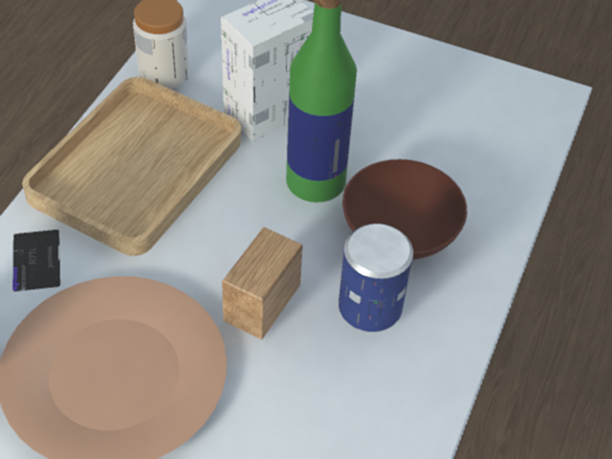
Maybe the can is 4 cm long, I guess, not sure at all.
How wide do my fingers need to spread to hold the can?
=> About 7 cm across.
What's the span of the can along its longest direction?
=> 13 cm end to end.
